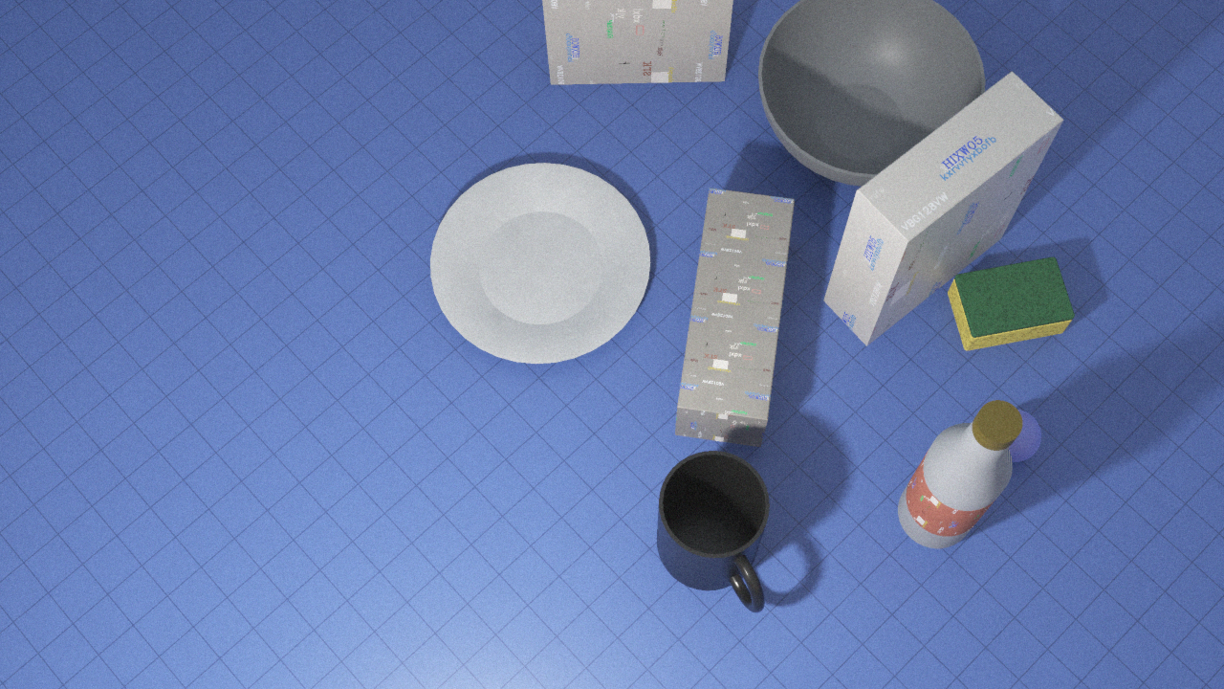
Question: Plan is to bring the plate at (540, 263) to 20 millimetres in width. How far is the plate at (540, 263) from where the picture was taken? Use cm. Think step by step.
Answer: Physical span ~ 18.7 cm
Edge pixels: (430, 263), (649, 263)
Apparent span = 649 - 430 = 219 px
Focal length ~ 1500 px
Depth = focal length * physical span / apparent span = 1500 * 18.7 / 219 = 128.1 cm
